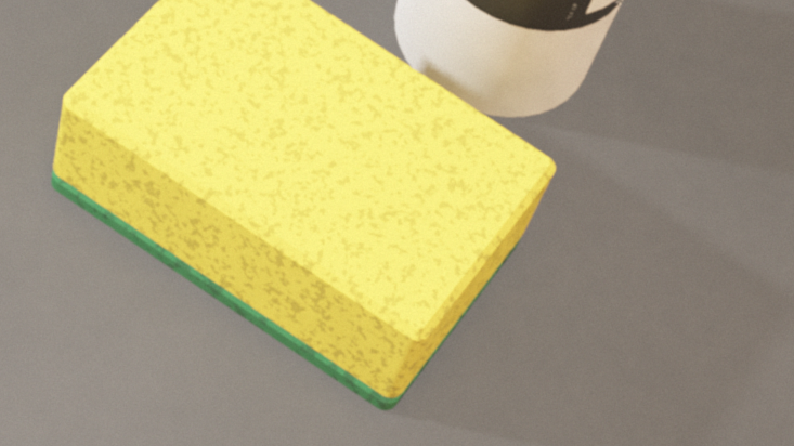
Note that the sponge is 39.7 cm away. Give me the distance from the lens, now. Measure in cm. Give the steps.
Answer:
Distance from the camera = 39.7 cm (given)
Answer: 39.7 cm
